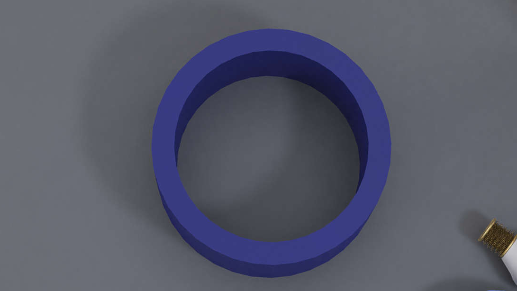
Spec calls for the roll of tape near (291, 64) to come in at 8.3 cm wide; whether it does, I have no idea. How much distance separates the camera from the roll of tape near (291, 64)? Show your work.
Real size: about 9.4 cm
Opposite edges: (169, 85), (368, 218)
Size in the image = sqrt((368 - 169)^2 + (218 - 85)^2) = 239 px
Focal length: about 1870 px
Depth = focal length * real size / size in the image = 1870 * 9.4 / 239 = 73.5 cm
